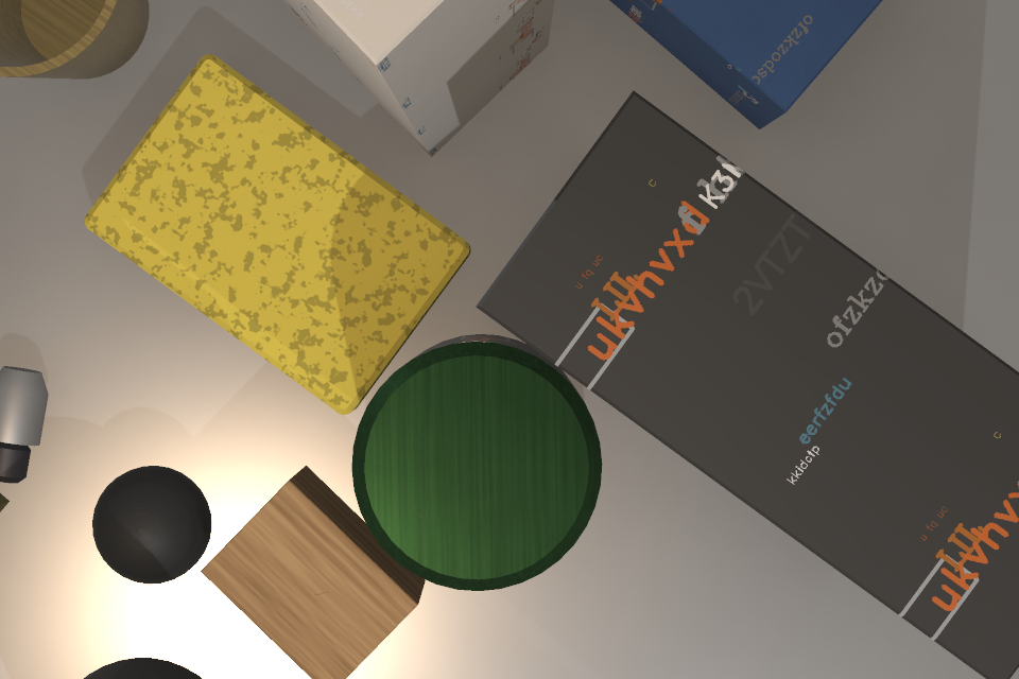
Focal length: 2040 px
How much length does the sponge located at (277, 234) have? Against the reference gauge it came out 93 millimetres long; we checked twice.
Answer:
Using the given value, 93 millimetres.
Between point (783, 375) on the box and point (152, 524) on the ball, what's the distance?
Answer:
It comes to 221 millimetres.
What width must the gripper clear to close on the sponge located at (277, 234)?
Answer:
60 millimetres wide.
